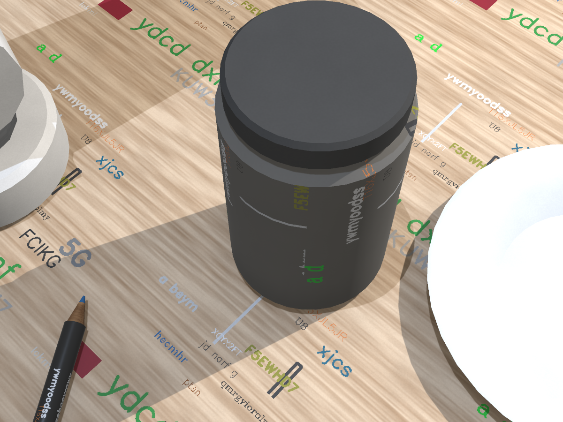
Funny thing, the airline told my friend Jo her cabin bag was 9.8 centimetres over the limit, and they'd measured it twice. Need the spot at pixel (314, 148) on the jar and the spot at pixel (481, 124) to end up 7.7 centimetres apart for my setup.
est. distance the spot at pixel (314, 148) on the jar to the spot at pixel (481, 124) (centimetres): 20.4
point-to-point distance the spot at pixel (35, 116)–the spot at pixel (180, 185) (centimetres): 8.3
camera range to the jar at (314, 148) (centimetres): 26.5
